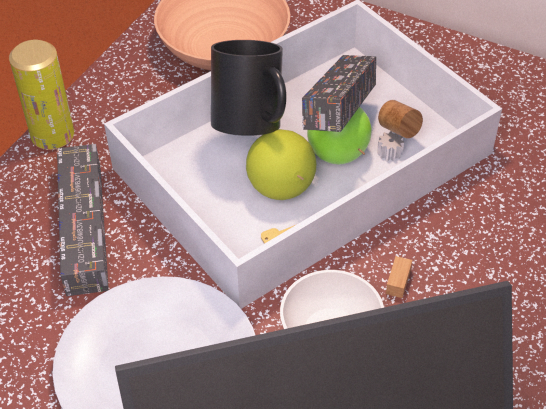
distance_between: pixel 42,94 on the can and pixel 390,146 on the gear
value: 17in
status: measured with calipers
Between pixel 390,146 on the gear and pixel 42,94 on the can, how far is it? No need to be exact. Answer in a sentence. Taking depth into account, pixel 42,94 on the can and pixel 390,146 on the gear are 17in apart.
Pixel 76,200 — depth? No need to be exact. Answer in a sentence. The range from the camera to pixel 76,200 is 46in.
